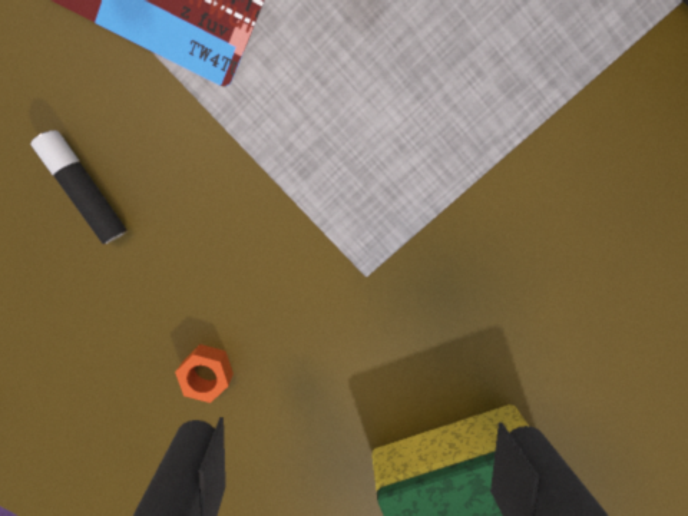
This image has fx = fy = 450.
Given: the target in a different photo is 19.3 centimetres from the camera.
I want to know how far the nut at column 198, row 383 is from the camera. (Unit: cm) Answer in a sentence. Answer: Relative to the camera, the nut at column 198, row 383 sits at a depth of 18.7 cm.
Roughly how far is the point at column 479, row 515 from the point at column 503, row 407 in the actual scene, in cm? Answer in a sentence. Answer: Going straight from the point at column 479, row 515 to the point at column 503, row 407 covers 4.3 cm.
